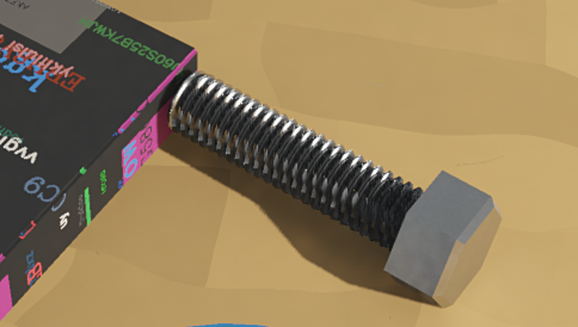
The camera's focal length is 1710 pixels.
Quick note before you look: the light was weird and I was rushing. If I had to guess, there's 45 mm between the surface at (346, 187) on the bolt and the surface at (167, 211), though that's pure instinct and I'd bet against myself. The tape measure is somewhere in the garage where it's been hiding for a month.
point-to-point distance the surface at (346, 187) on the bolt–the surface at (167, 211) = 54 mm
